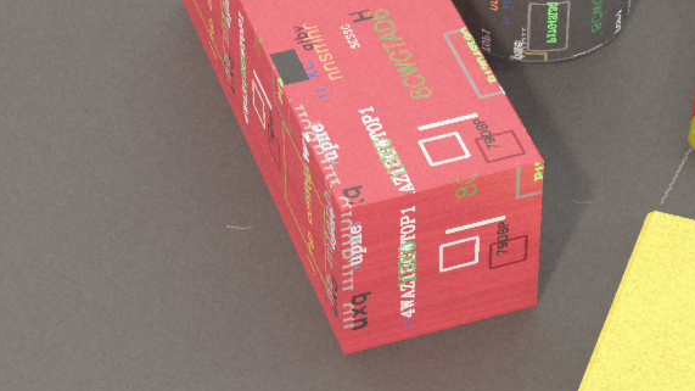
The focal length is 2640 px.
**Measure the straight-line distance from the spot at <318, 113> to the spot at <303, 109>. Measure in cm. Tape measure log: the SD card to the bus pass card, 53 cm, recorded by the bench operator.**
approx 0.6 cm

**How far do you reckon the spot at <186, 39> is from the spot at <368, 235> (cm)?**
roughly 18.6 cm

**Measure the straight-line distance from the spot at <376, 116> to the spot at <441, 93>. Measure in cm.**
Roughly 2.5 cm.

